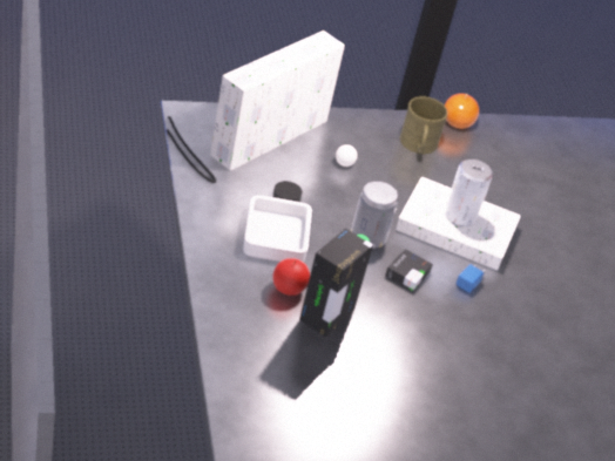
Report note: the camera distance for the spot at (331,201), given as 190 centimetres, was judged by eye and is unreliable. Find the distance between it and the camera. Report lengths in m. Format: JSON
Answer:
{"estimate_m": 2.52}
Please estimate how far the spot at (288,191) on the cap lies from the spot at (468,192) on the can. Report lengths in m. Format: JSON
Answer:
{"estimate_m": 0.35}
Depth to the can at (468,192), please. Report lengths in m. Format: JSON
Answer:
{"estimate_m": 2.42}
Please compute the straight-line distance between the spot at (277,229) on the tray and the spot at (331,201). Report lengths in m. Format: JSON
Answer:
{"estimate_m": 0.15}
